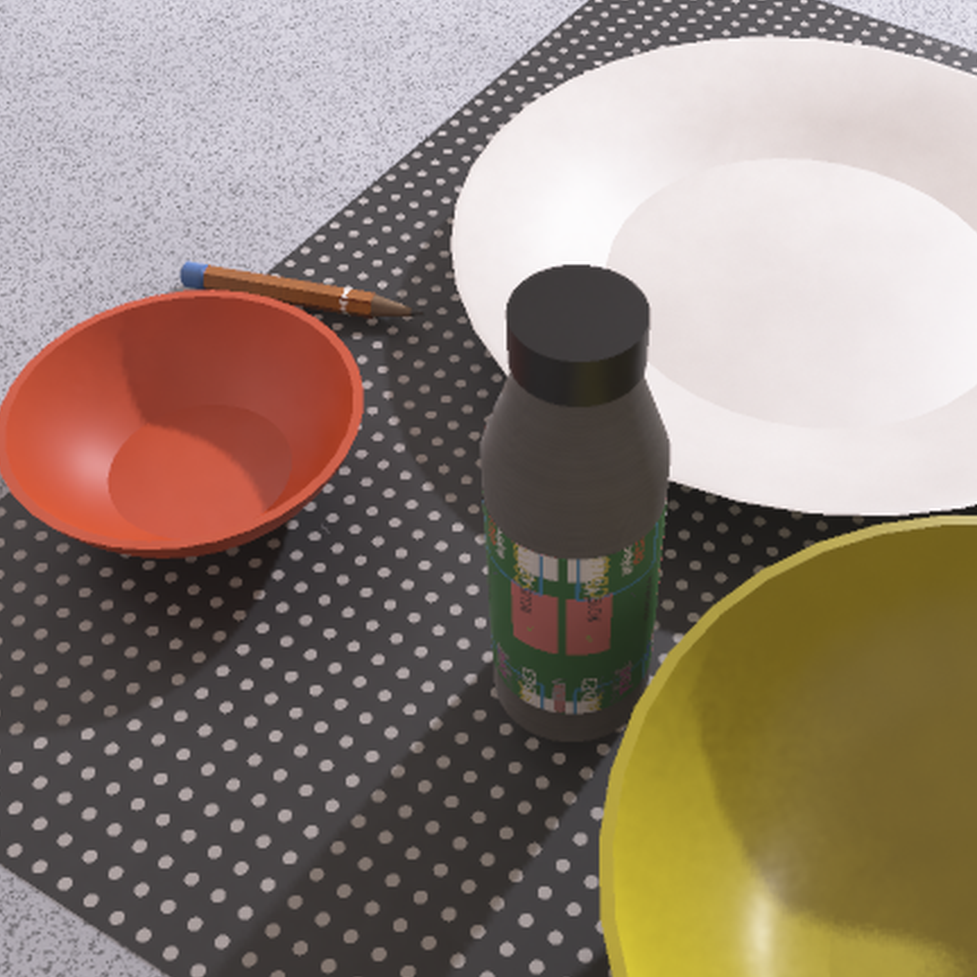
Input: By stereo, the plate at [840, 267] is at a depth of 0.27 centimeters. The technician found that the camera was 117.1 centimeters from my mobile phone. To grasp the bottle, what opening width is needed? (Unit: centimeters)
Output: 4.1 centimeters.
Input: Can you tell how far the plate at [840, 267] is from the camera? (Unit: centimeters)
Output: I think there's been a mix-up: it looks like 50 centimeters, not 0.27 centimeters.
